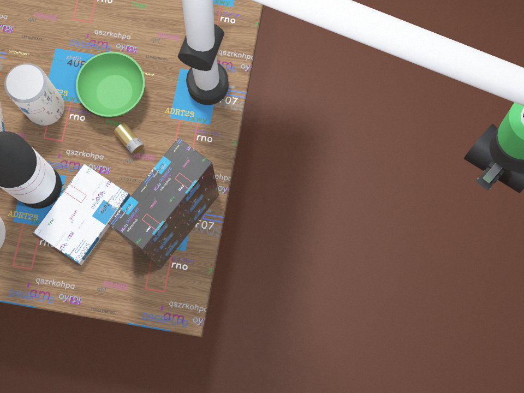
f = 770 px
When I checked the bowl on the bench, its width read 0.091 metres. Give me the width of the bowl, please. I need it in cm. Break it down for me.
Actual size = 9.1 cm, as given
So the width is 9.1 cm.
